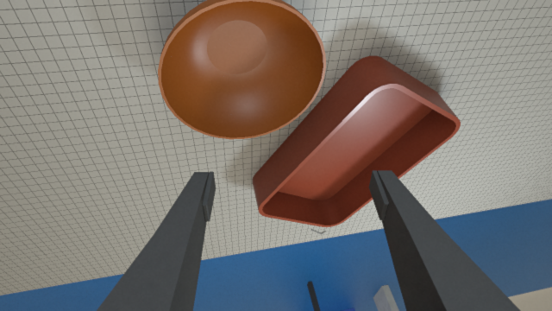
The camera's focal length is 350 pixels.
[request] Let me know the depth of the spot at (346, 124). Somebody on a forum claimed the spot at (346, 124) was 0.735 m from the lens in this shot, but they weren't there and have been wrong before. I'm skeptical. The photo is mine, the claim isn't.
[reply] 0.551 m
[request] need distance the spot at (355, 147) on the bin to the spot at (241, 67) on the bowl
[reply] 0.264 m
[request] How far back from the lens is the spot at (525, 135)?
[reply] 0.692 m
